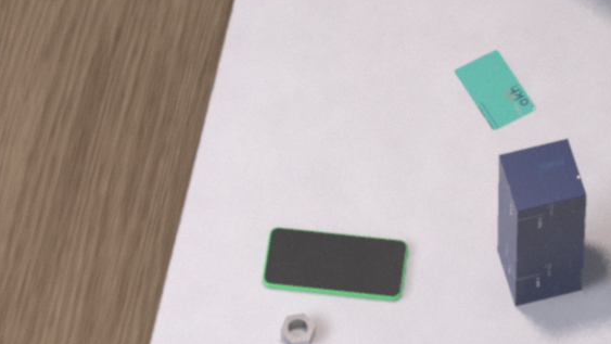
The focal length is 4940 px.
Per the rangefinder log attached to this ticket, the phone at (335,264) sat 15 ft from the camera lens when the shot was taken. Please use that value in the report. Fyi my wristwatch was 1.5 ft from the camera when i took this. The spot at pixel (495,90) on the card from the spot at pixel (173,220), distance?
2.9 ft
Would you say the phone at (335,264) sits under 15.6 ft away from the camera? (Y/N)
Y
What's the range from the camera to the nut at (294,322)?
14.9 ft
